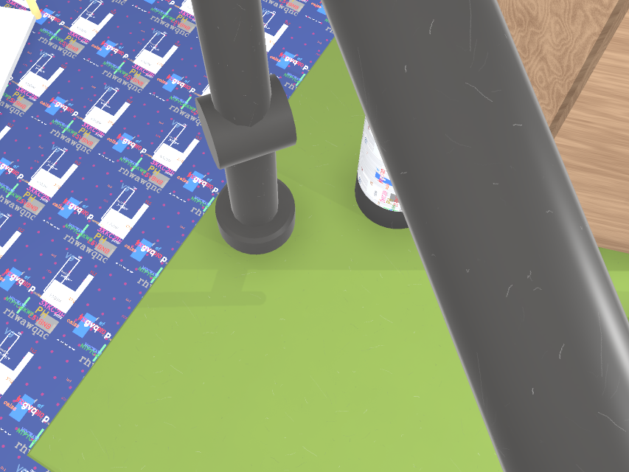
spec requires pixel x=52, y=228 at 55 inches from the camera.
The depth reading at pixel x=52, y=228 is 57.4 inches.
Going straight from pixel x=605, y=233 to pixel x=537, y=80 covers 8.1 inches.
